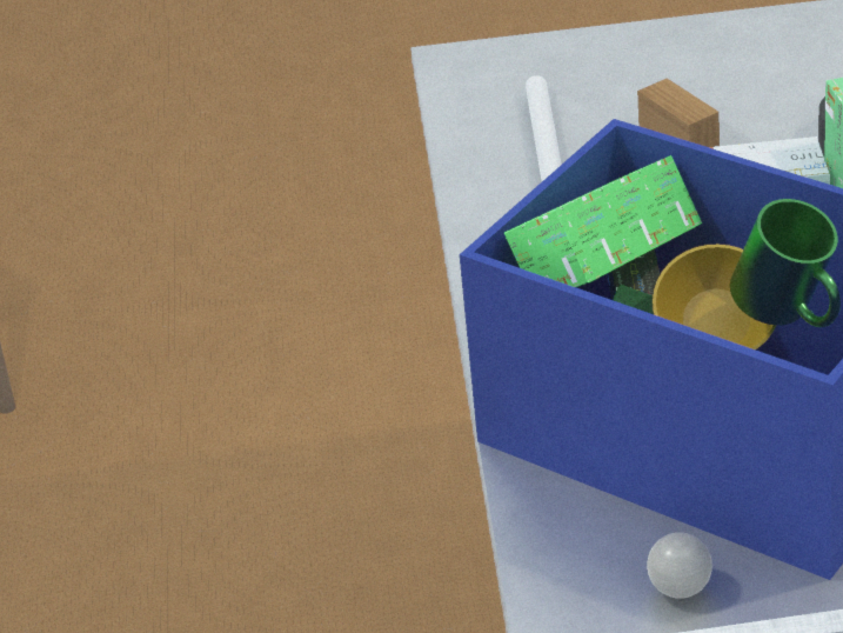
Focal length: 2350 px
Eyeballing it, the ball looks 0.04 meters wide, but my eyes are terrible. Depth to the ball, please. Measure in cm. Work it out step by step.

True size ~ 5.5 cm
Endpoints: (656, 542), (702, 588)
Apparent size = sqrt((702 - 656)**2 + (588 - 542)**2) = 65 px
Depth = focal length * true size / apparent size = 2350 * 5.5 / 65 = 198.8 cm
